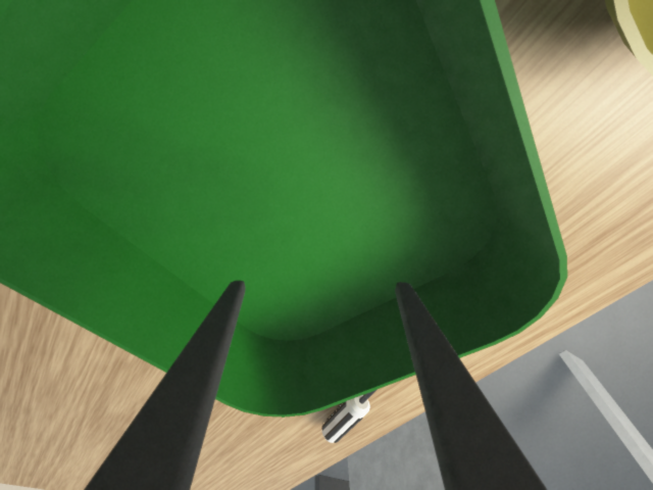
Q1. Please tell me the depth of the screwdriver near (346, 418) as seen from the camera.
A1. 274 mm

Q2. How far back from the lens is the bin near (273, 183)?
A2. 158 mm

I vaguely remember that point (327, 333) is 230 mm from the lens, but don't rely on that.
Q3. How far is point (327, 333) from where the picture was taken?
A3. 225 mm

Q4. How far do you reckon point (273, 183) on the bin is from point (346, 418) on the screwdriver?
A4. 222 mm

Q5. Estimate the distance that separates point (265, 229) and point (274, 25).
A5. 94 mm

